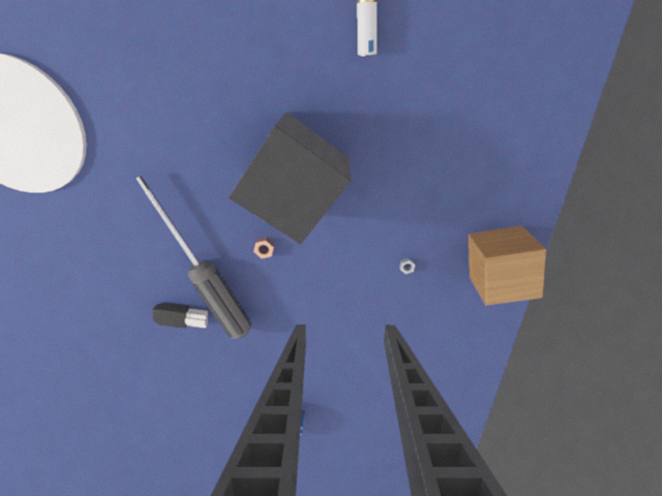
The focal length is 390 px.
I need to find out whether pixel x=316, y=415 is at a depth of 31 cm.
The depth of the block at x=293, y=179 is 21 cm.
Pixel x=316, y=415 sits 37 cm from the camera.
